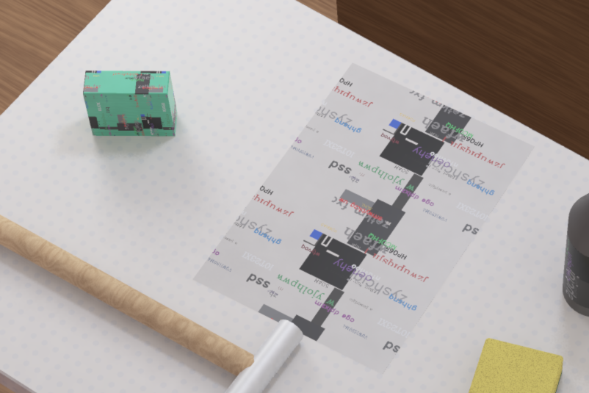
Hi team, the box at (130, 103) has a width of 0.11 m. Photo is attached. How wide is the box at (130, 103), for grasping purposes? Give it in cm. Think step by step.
Physical span = 11.0 cm (given)
There's nothing to calculate: the width is 11.0 cm.
